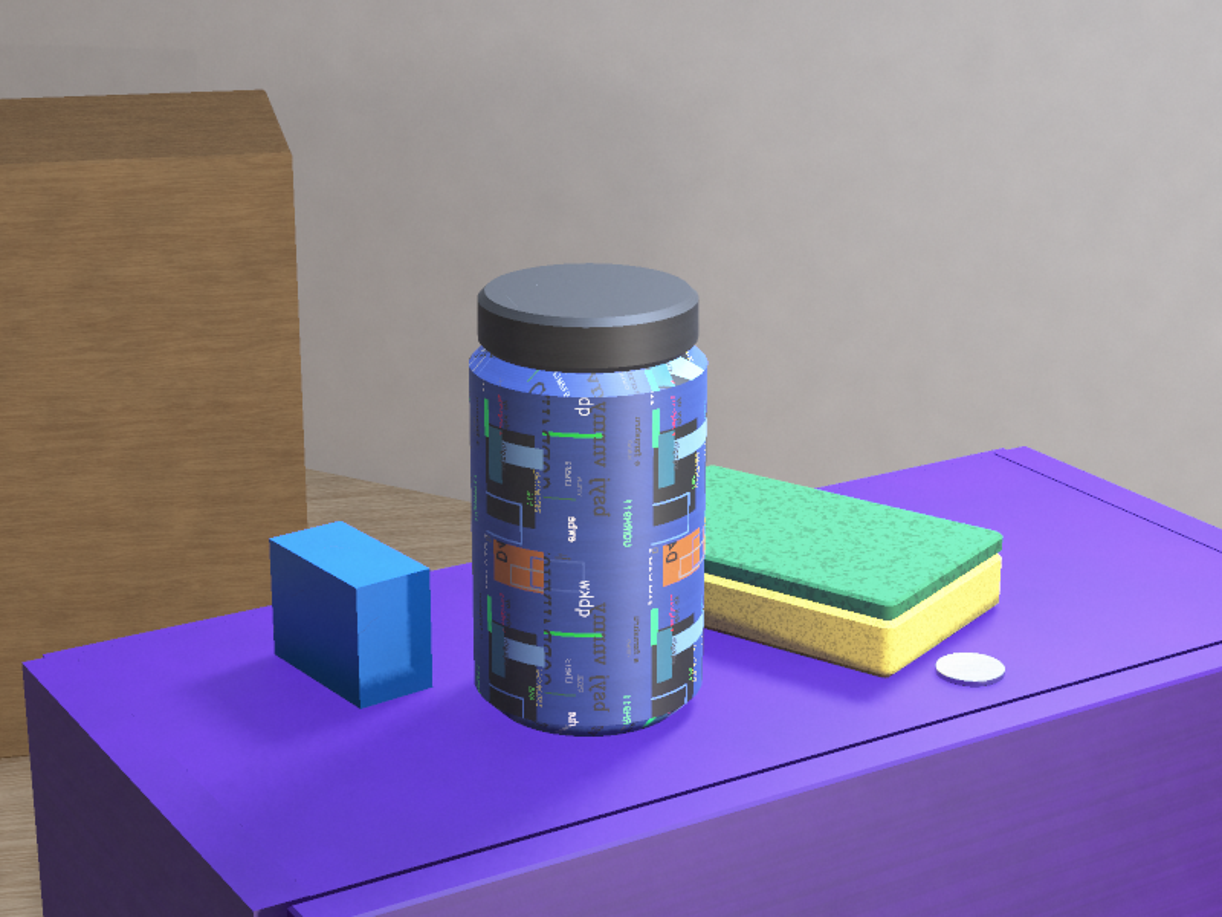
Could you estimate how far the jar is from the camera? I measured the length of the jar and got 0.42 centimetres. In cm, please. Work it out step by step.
0.42 centimetres can't be right, so I'll go by the picture.
Actual size ~ 12.9 cm
Edges: (588, 263), (588, 735)
Apparent size = 735 - 263 = 472 px
Focal length ~ 2450 px
Depth = focal length * actual size / apparent size = 2450 * 12.9 / 472 = 67.0 cm
